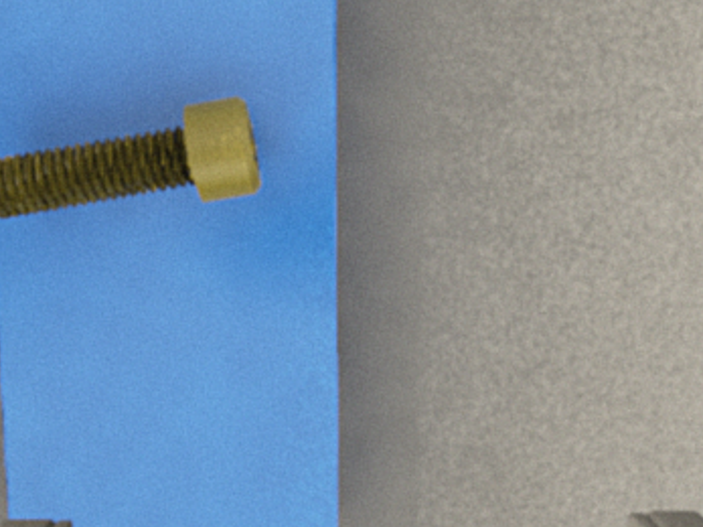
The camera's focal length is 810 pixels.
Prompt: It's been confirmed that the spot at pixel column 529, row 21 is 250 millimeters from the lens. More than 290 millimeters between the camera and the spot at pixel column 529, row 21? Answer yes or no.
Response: no

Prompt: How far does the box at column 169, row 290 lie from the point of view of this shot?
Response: 227 millimeters.

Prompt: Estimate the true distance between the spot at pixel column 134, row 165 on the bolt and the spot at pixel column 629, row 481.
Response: 188 millimeters

